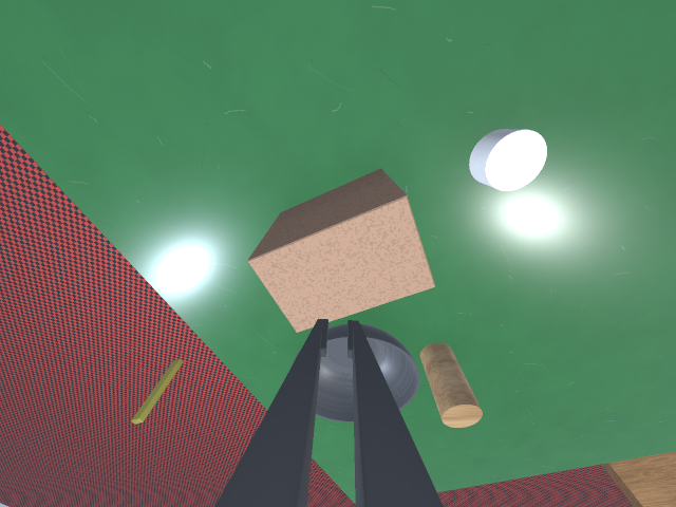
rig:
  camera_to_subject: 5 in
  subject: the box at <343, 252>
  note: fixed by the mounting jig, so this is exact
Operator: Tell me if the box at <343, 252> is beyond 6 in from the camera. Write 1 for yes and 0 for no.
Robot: 0
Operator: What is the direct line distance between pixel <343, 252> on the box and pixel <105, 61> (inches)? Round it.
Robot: roughly 8 in
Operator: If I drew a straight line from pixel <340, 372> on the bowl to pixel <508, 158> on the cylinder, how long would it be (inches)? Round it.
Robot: roughly 10 in
